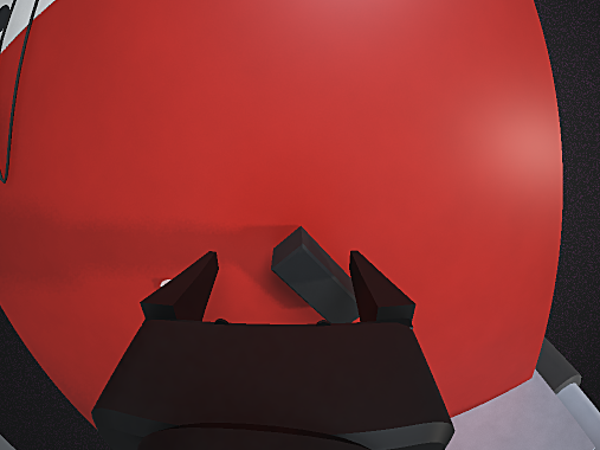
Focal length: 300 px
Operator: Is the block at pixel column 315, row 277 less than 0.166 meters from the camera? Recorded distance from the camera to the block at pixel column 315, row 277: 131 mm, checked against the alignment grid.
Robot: yes
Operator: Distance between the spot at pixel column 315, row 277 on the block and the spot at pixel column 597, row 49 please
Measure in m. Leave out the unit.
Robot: 1.302
